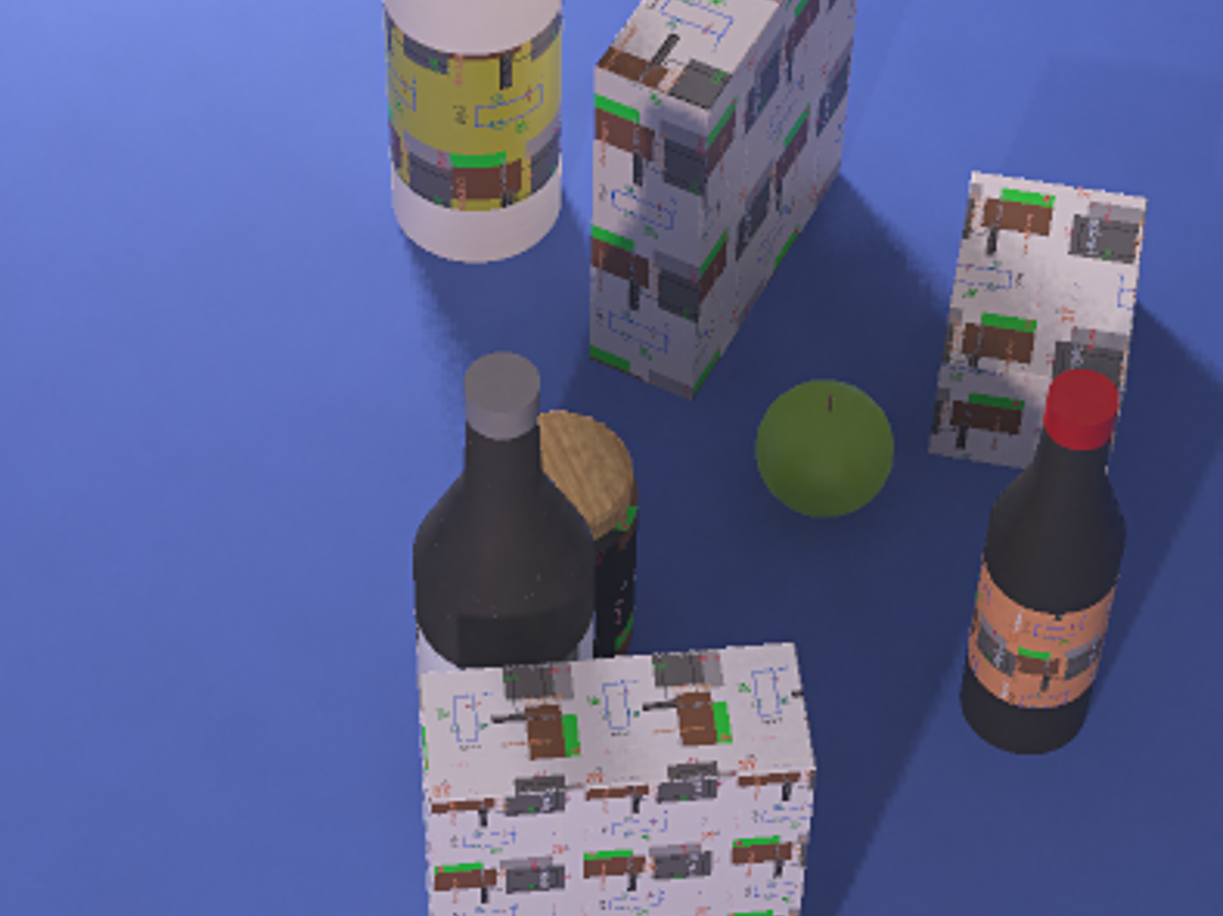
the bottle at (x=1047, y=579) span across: 0.06 meters
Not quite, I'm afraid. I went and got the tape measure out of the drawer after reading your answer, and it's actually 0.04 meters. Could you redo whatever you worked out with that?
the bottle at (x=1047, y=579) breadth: 0.04 meters
